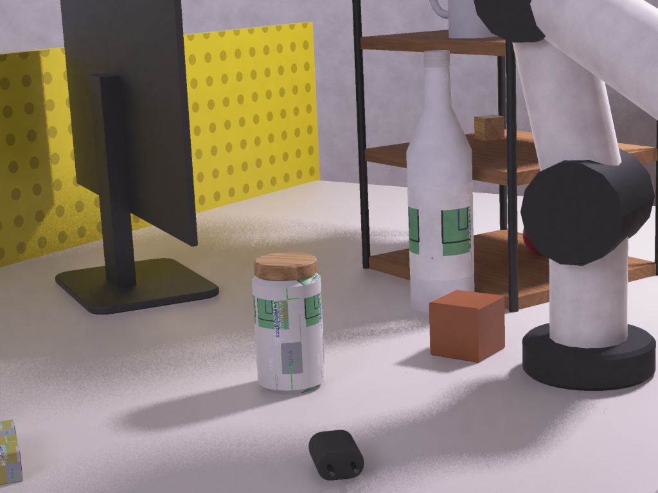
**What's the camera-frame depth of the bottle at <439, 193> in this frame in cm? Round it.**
Looks like 141 centimeters.

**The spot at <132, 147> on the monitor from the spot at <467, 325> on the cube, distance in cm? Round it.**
It's about 52 centimeters.

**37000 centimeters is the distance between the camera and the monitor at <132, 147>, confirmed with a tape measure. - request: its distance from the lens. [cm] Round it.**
It looks closer to 154 centimeters, so I'd double-check that 37000 centimeters.

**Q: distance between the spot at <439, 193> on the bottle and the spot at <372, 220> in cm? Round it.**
Roughly 58 centimeters in a straight line.

